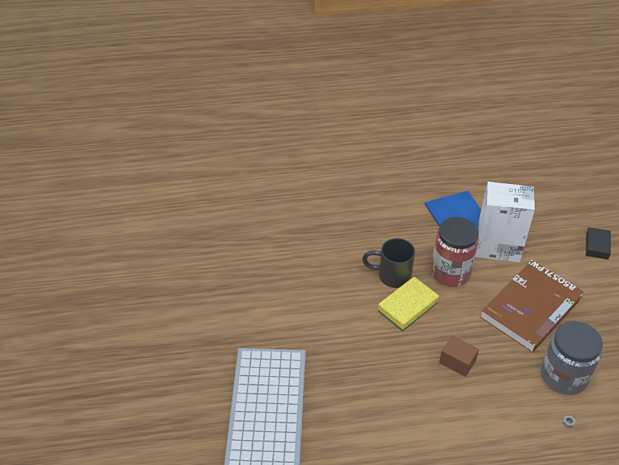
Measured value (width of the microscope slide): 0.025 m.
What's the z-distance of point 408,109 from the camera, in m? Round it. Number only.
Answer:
2.1
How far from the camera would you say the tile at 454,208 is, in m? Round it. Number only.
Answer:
1.8
